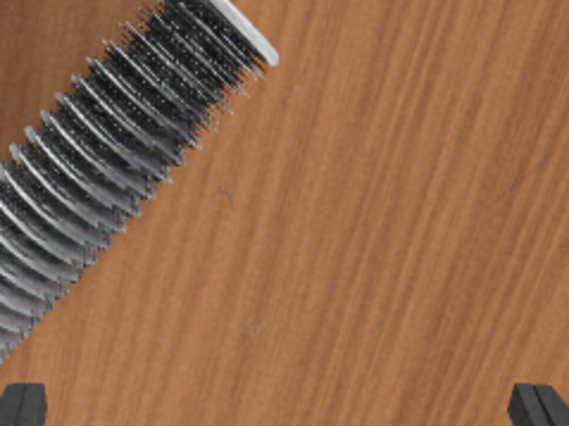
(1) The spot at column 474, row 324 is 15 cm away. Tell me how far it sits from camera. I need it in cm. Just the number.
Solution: 15
